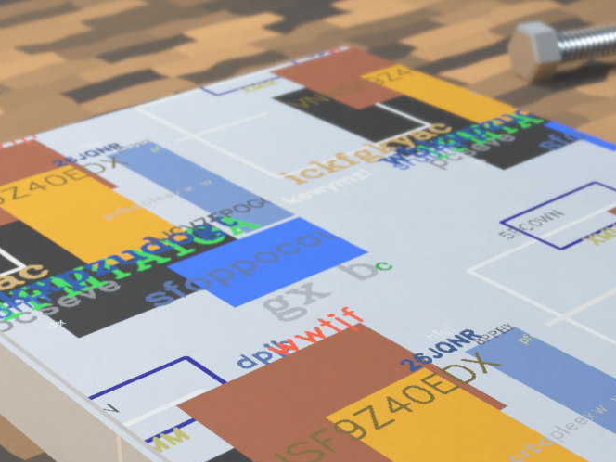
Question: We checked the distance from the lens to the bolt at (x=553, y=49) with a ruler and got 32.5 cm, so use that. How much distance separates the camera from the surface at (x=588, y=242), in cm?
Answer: ~22 cm

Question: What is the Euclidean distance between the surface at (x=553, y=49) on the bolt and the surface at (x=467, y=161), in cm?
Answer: ~8.7 cm

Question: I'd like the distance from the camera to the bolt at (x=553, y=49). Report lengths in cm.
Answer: 32.5 cm

